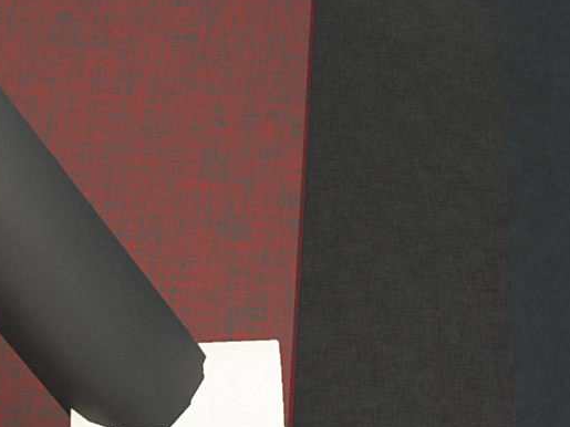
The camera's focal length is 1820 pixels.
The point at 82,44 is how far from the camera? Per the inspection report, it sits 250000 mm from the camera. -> I think there's been a mix-up: it looks like 911 mm, not 250000 mm.
